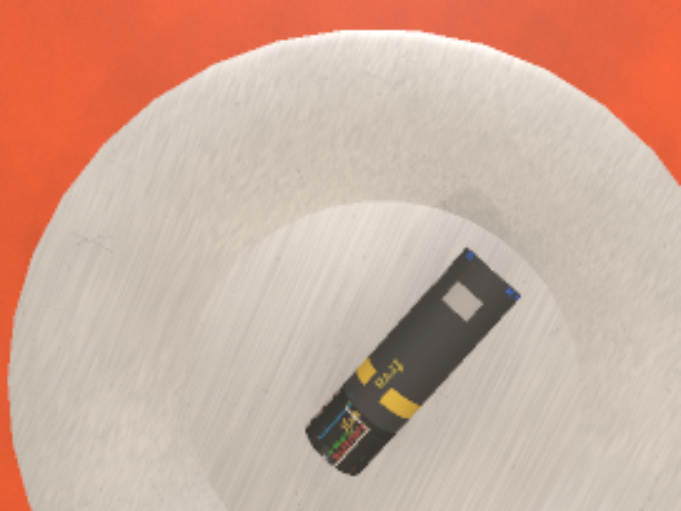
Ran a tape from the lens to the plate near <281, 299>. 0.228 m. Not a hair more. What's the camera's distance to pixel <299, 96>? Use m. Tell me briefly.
Along the camera's viewing axis, pixel <299, 96> is 0.211 m out.

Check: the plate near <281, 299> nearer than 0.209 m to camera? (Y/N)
N

